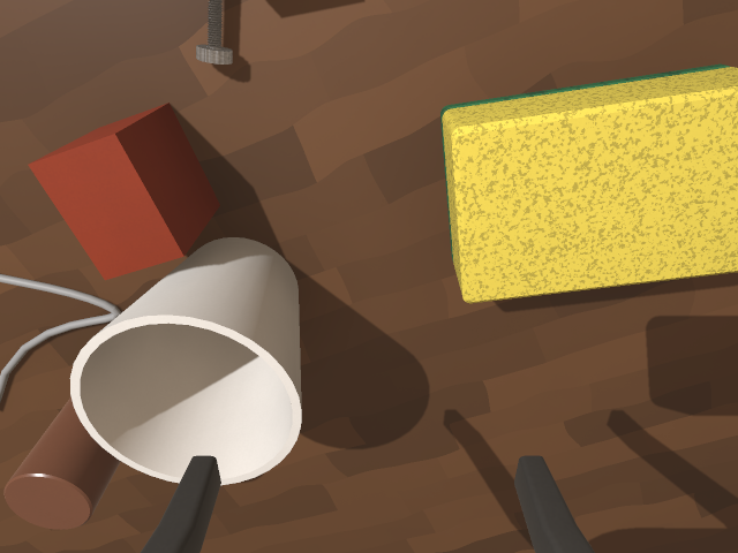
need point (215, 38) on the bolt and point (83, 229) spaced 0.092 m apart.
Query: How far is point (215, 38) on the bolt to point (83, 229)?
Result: 0.078 m
